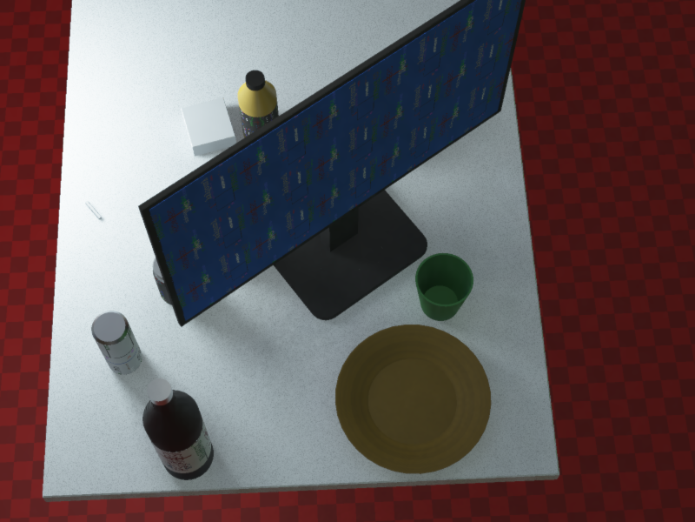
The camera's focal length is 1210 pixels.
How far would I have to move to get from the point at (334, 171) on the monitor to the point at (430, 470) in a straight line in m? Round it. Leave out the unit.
0.5
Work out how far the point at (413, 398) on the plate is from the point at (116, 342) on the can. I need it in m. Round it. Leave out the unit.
0.4
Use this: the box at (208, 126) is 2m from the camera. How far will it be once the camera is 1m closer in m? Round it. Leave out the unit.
1
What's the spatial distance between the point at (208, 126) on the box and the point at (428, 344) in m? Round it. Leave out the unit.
0.5
